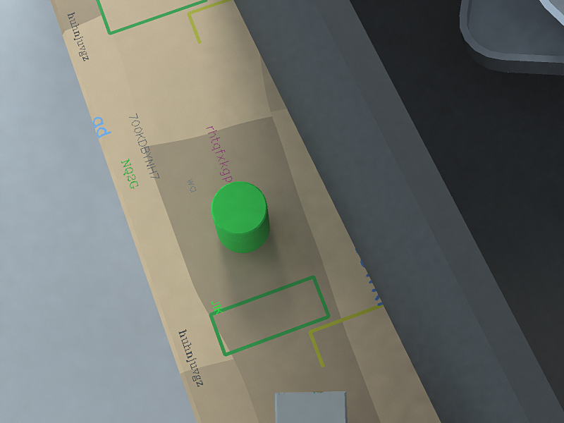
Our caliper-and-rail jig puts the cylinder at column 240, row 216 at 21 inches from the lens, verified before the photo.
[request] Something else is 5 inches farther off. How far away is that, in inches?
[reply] Going by the figure you gave, it's 26 inches.
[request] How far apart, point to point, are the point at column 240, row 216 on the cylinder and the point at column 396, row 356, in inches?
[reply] I get 3.7 inches.
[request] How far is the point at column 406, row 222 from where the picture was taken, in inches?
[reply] The depth is 16.6 inches.
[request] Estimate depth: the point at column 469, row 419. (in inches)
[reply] 18.3 inches.
